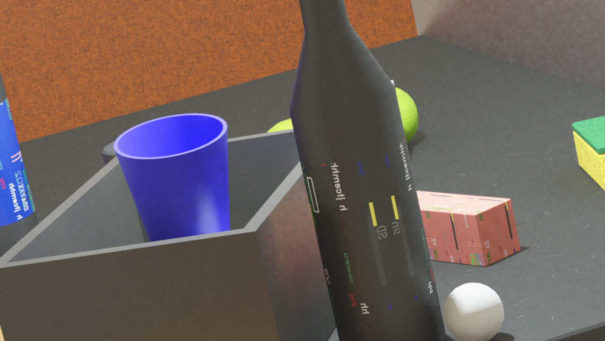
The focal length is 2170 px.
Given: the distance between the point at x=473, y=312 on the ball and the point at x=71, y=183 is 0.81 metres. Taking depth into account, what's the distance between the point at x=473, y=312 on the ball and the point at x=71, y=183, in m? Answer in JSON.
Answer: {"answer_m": 0.81}
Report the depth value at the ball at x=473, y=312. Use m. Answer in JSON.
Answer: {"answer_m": 1.36}
